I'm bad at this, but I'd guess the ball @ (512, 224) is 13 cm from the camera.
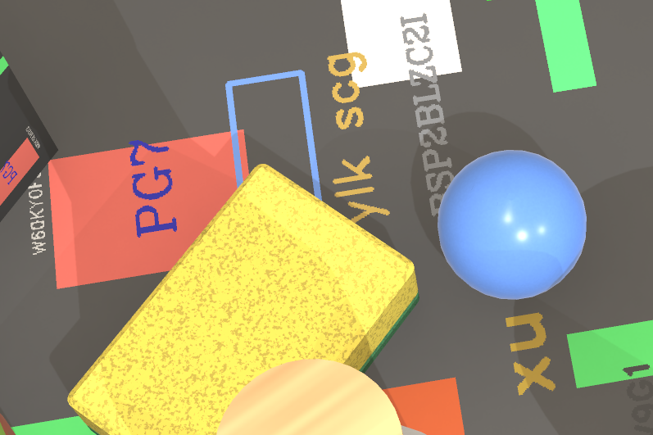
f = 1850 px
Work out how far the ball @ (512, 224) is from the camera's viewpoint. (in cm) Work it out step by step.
Actual span: about 4.2 cm
Edges: (437, 224), (586, 224)
Span in pixels = 586 - 437 = 149 px
Depth = focal length * actual span / span in pixels = 1850 * 4.2 / 149 = 52.1 cm
